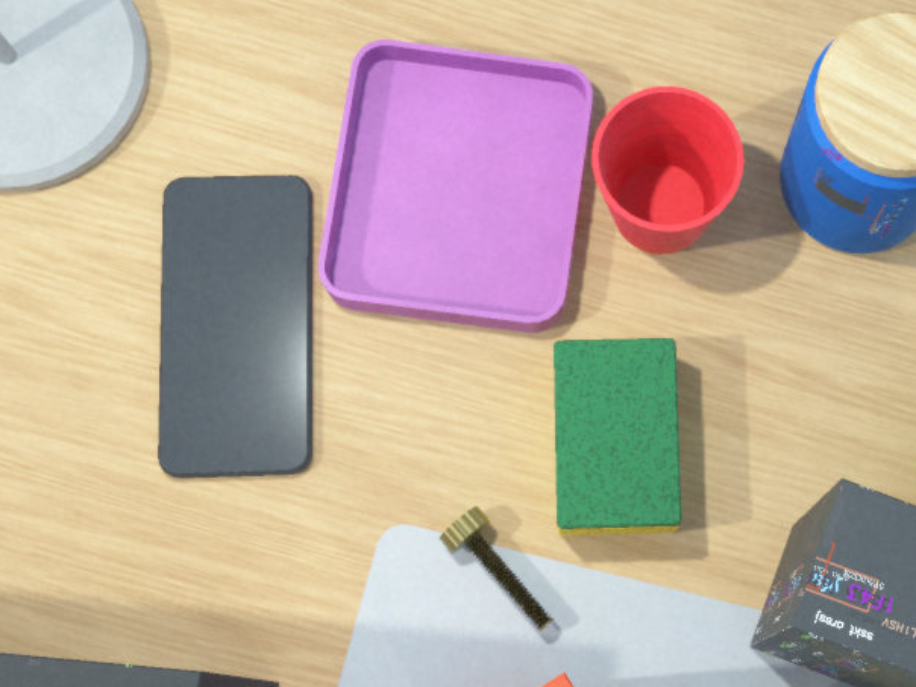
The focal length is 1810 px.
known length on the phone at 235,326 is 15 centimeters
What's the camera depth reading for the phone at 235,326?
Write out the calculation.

True size = 15.0 cm (given)
Endpoints: (235, 176), (235, 475)
Apparent size = 475 − 176 = 299 px
Depth = focal length × true size / apparent size = 1810 × 15.0 / 299 = 90.8 cm
